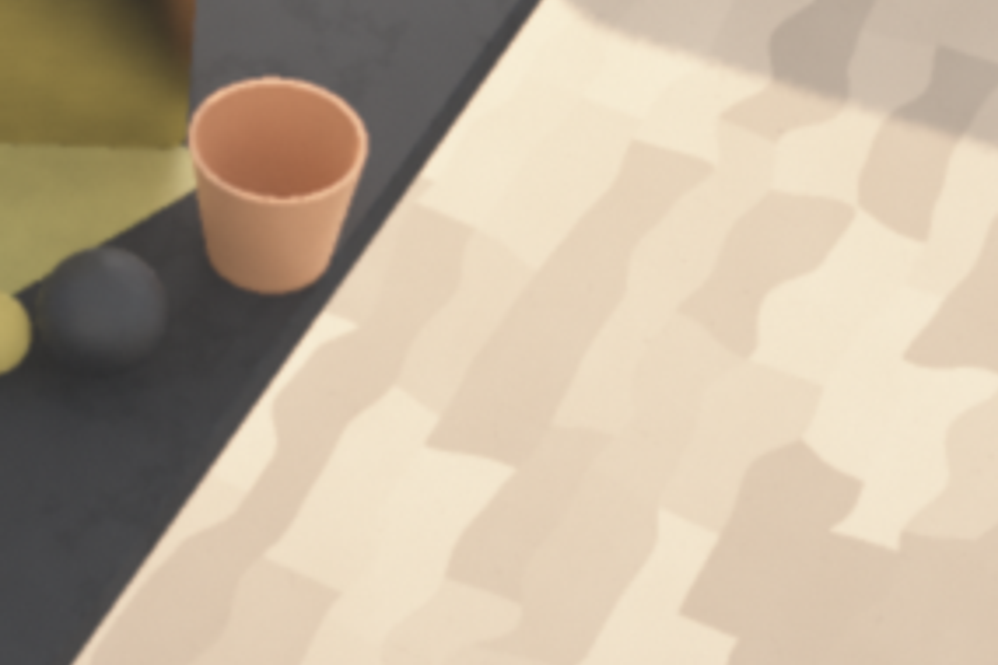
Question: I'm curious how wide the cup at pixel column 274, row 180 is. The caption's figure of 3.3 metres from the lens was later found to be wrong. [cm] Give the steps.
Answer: Distance ≈ 268.4 cm
Edge pixels: (197, 187), (351, 187)
Apparent span = 351 - 197 = 154 px
Focal length ≈ 5250 px
Real span = distance * apparent span / focal length = 268.4 * 154 / 5250 = 7.9 cm
